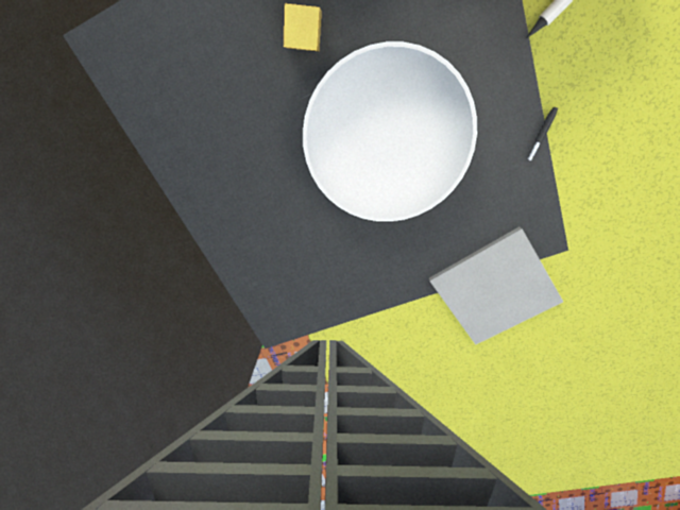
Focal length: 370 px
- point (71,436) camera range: 51.6cm
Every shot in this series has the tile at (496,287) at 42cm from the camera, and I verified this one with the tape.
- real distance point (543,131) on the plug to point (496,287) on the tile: 16.9cm
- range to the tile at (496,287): 42cm
